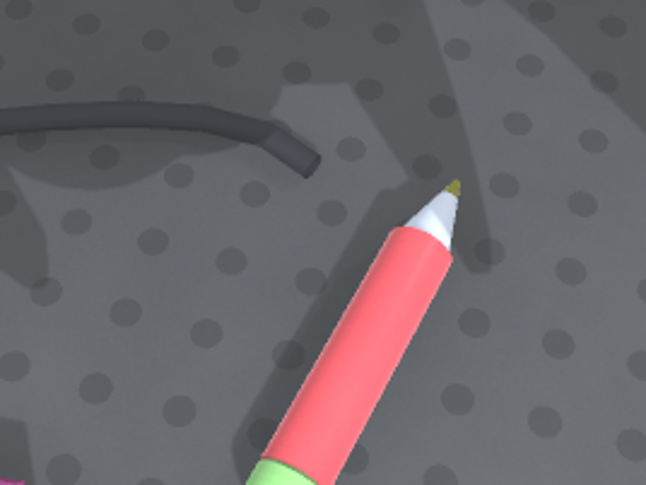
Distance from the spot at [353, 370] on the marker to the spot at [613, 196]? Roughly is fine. Approximately 8cm.
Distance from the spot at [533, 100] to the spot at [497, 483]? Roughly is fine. Approximately 10cm.
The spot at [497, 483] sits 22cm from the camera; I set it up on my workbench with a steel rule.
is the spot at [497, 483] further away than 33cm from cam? No.
